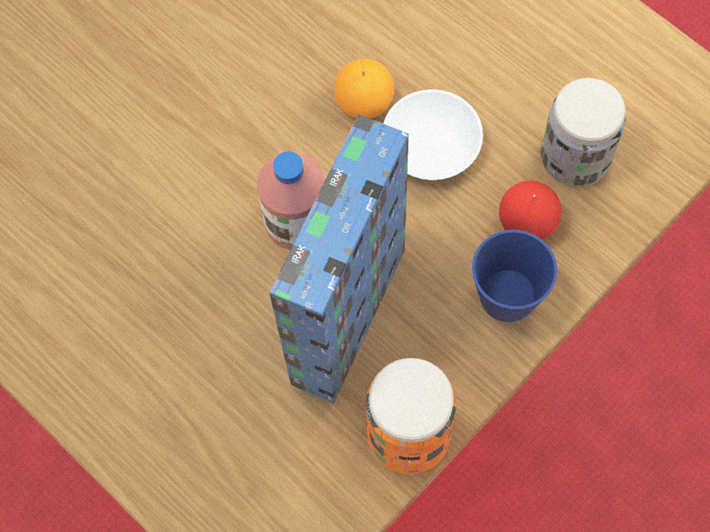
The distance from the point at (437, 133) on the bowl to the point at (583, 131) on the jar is 0.19 metres.
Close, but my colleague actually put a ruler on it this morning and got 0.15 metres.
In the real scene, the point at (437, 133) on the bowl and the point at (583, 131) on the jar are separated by 0.15 metres, point to point.
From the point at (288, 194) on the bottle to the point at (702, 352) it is 0.95 metres.
